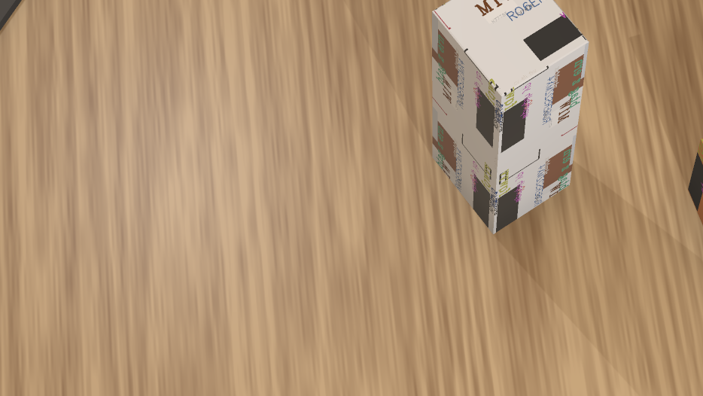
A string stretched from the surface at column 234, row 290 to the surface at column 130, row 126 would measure 0.15 meters.
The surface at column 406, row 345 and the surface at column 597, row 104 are 0.22 meters apart.
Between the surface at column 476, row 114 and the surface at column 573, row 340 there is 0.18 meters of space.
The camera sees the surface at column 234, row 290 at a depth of 1.38 meters.
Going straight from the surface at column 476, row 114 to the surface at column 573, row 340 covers 0.18 meters.
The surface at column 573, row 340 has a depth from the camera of 1.36 meters.
